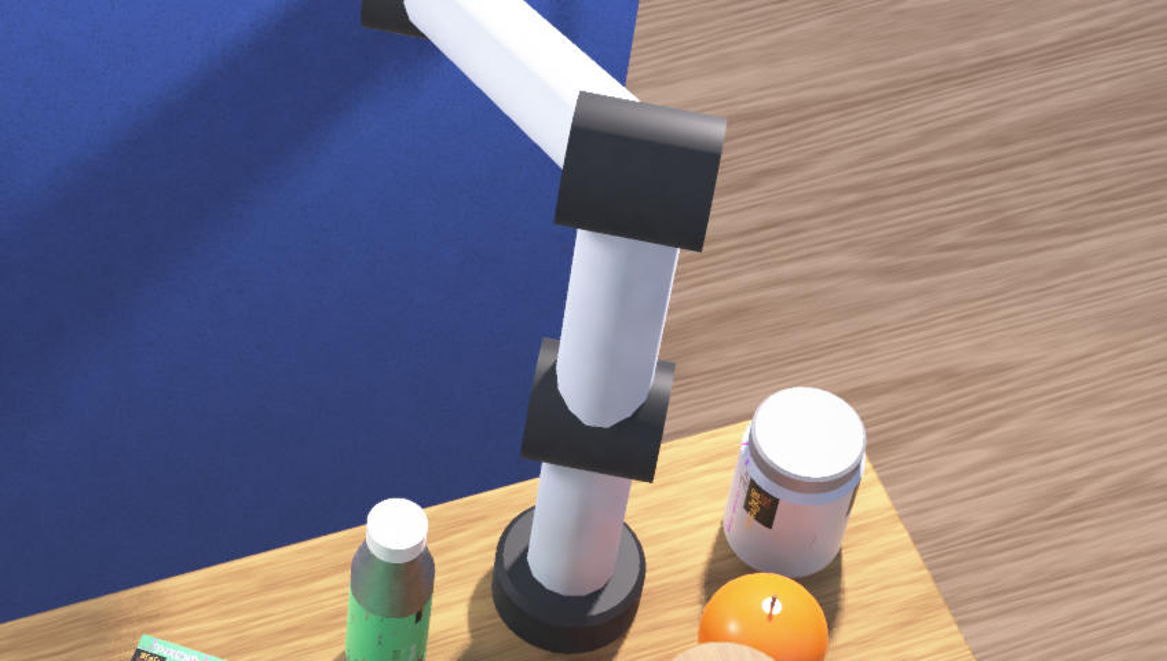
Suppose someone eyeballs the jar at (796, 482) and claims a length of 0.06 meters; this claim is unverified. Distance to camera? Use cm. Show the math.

True span ≈ 10.7 cm
Endpoints: (773, 573), (819, 390)
Apparent span = √((819 − 773)² + (573 − 390)²) = 189 px
Focal length ≈ 2970 px
Distance = focal length × true span / apparent span = 2970 × 10.7 / 189 = 168.1 cm
